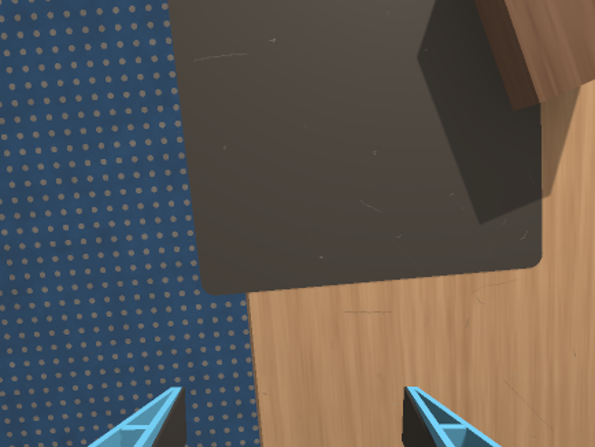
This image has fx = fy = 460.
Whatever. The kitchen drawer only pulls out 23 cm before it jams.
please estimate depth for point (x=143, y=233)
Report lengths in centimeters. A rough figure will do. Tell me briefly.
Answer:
Close to 98 cm.
